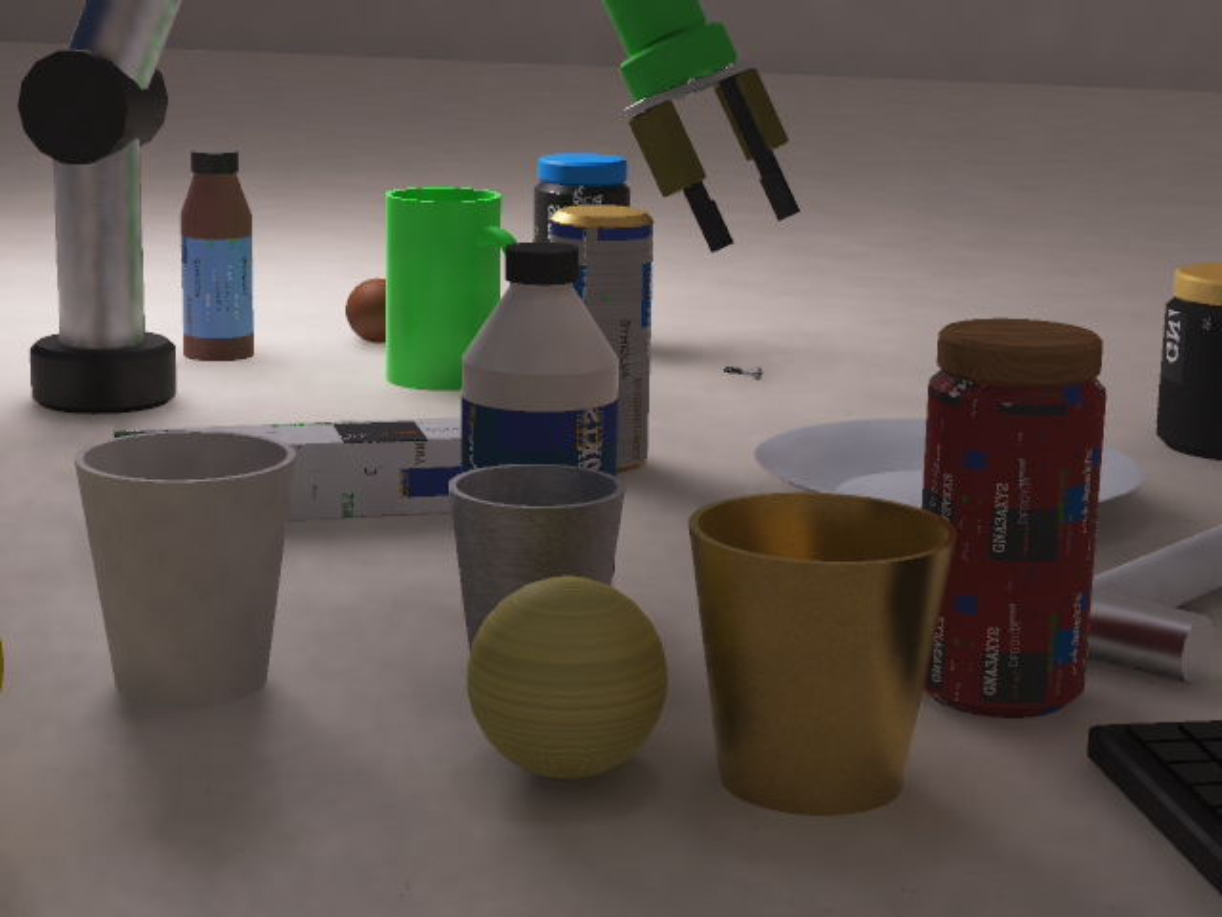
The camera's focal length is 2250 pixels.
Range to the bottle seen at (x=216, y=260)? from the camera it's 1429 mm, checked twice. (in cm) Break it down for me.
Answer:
Distance from the camera ≈ 142.9 cm (as stated)
No estimate is needed, so the answer is 142.9 cm.
